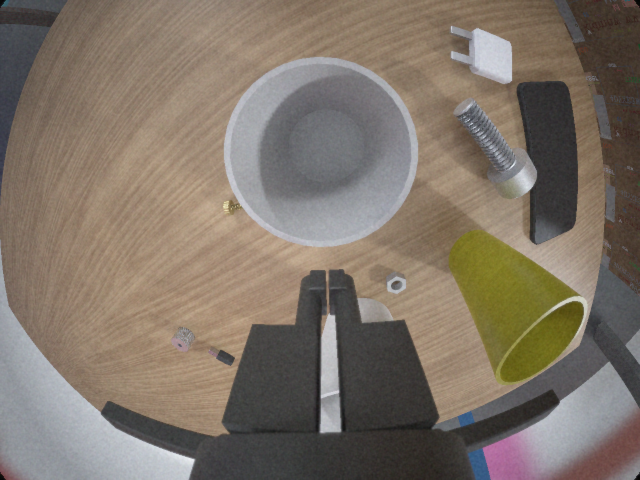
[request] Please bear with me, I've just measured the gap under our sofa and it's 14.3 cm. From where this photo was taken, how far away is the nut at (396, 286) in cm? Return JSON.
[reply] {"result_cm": 20.5}
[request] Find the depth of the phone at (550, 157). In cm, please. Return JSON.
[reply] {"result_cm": 13.8}
